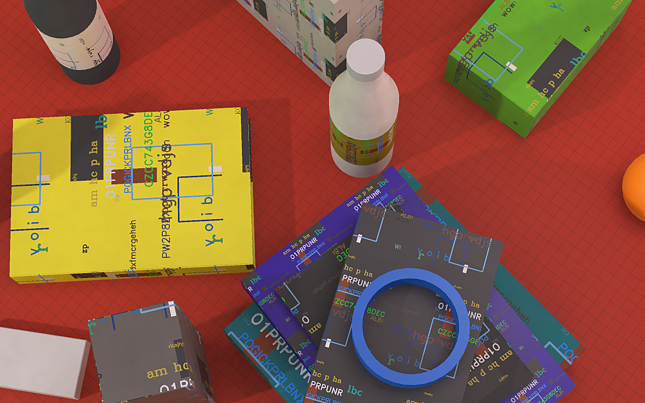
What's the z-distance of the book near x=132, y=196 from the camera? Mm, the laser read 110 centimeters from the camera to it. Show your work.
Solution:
Distance from the camera = 110.0 cm (given)
No estimate is needed, so the answer is 110.0 cm.
